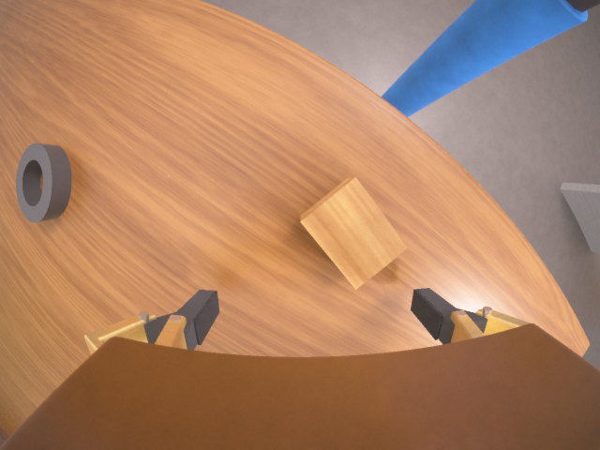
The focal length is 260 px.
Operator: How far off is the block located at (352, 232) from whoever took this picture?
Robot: Approx. 114 mm.
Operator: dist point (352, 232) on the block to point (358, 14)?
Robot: Approx. 1155 mm.
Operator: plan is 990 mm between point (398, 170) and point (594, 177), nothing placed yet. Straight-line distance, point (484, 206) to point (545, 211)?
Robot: Approx. 1425 mm.
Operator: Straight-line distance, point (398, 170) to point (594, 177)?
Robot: Approx. 2041 mm.
